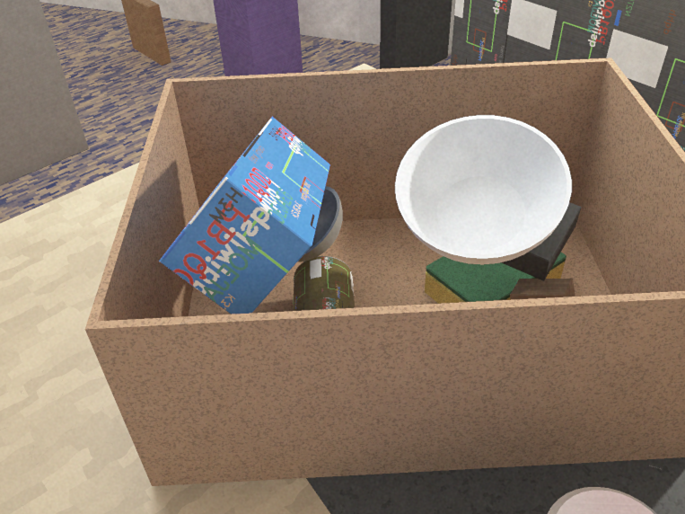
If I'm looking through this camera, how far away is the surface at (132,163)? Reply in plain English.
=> Estimated at 94.5 inches.
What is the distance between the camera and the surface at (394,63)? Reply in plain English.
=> Roughly 107.9 inches from the viewpoint.
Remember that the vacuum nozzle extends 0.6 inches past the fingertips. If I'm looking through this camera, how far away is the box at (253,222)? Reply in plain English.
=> Maybe 15.6 inches.
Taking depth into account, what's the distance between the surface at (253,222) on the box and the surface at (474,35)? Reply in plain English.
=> Just about 31.9 inches.
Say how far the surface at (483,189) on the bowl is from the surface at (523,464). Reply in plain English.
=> The distance is about 8.1 inches.
